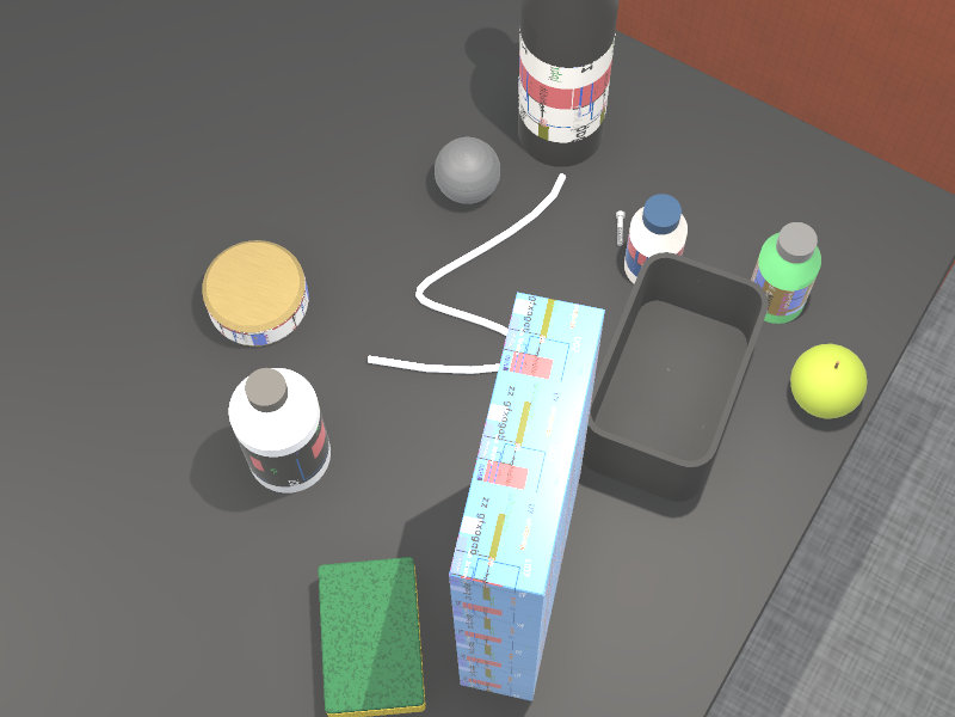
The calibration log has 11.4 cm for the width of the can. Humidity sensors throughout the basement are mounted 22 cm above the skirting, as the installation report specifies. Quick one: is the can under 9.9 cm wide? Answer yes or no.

no

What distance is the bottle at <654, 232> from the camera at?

165.4 cm

